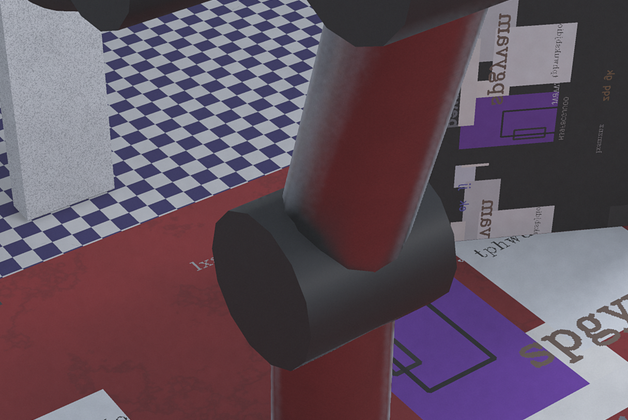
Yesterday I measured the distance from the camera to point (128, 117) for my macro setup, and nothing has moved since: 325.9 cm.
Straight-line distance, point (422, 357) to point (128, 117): 230.9 cm.
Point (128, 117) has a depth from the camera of 325.9 cm.
